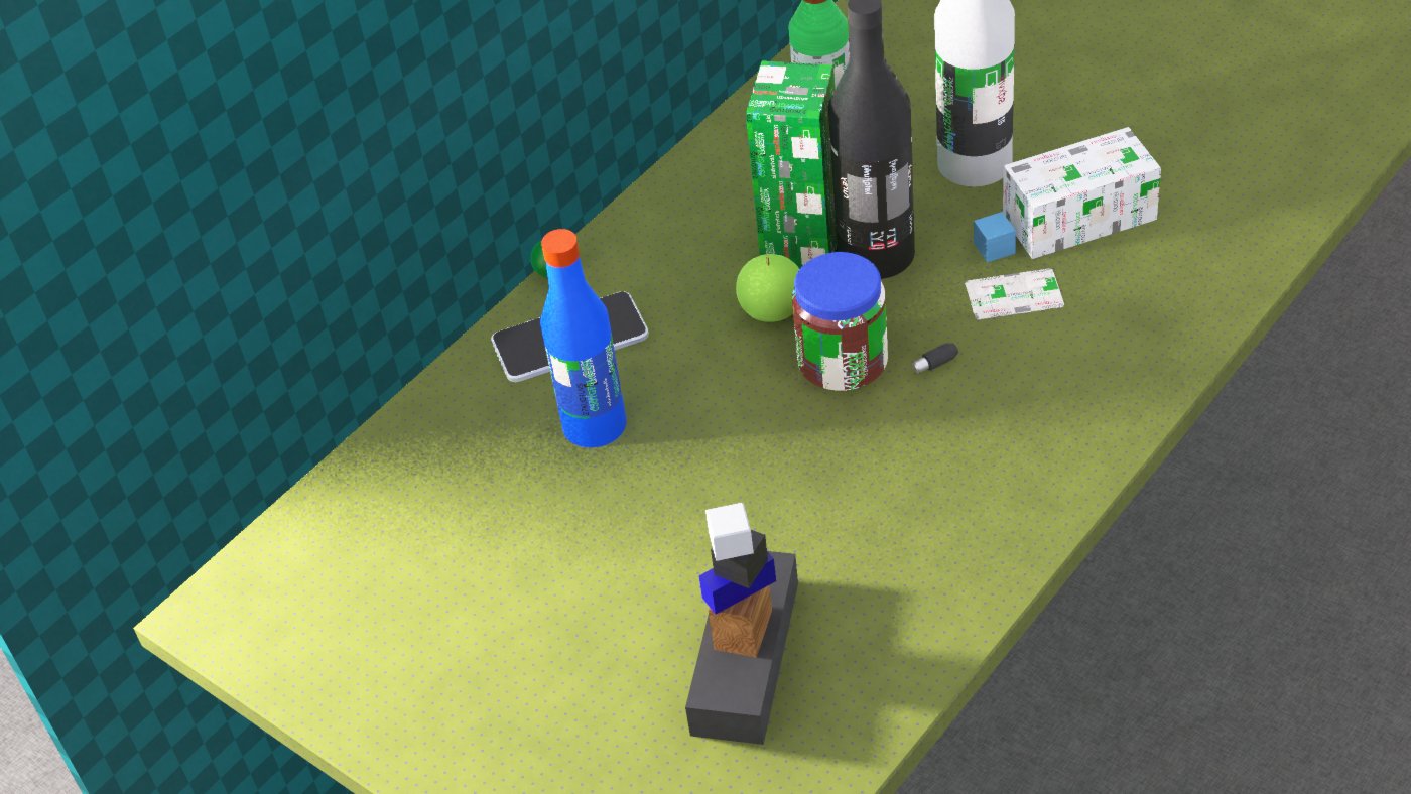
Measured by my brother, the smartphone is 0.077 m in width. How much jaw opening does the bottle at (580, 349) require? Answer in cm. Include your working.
Distance ~ 187.1 cm
Edges: (545, 344), (610, 331)
Size in the image = sqrt((610 - 545)**2 + (344 - 331)**2) = 66 px
Focal length ~ 2130 px
True size = distance * size in the image / focal length = 187.1 * 66 / 2130 = 5.8 cm
